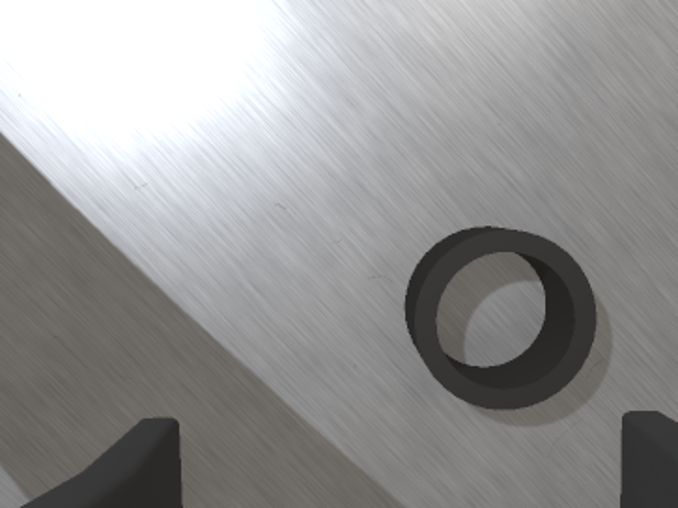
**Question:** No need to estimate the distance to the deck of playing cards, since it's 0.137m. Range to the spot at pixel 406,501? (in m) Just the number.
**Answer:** 0.412

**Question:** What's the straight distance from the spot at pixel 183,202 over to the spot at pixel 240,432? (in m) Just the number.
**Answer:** 0.147

